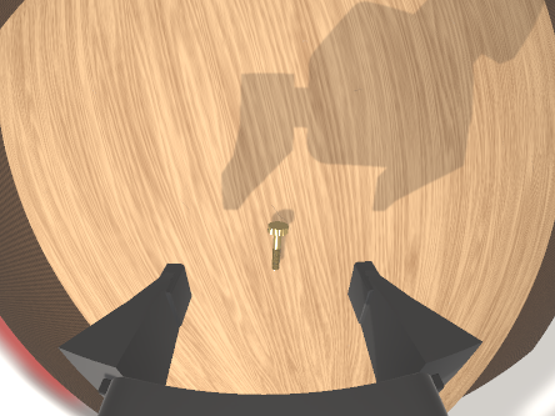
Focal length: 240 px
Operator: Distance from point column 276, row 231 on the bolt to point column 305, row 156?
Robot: 1.8 inches
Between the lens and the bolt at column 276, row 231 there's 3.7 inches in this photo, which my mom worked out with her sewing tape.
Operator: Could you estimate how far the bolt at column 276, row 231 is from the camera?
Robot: 3.7 inches
